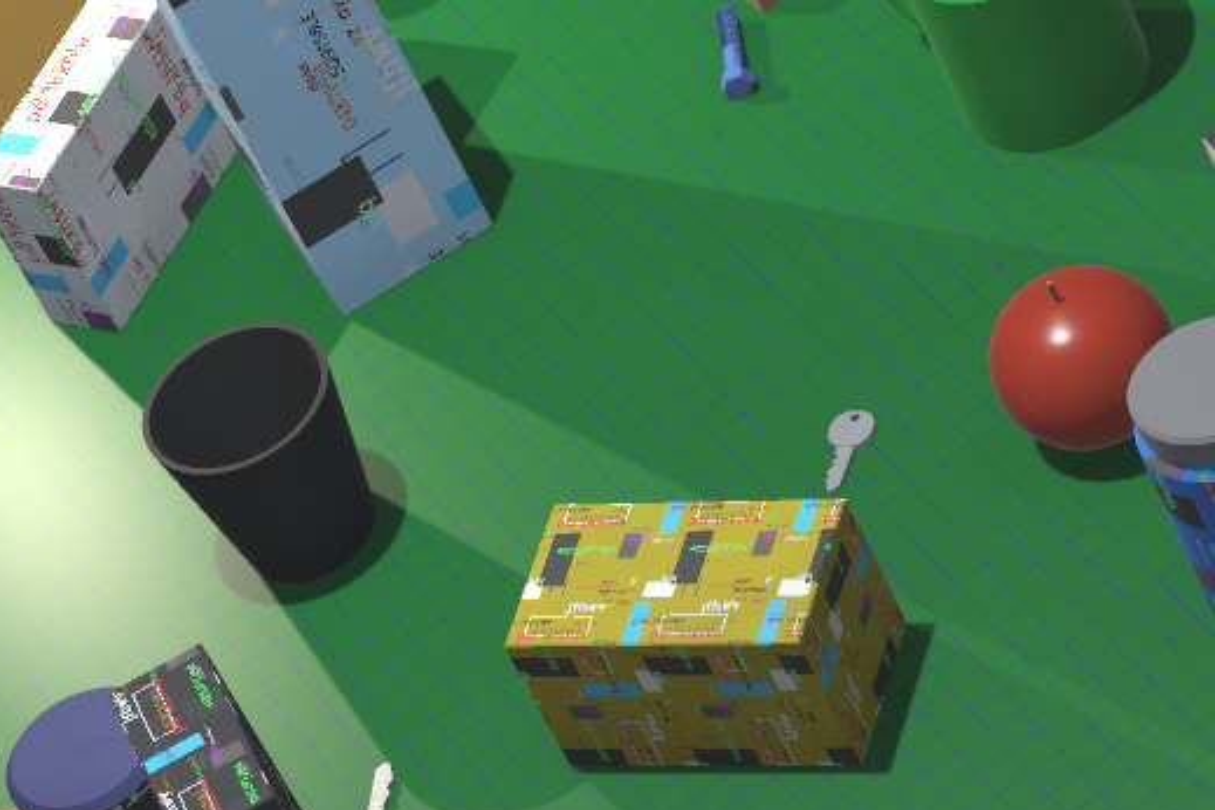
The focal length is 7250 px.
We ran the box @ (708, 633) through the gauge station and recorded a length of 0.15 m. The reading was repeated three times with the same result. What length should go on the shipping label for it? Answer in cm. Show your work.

Physical size = 15.0 cm (as stated)
There's nothing to calculate: the length is 15.0 cm.
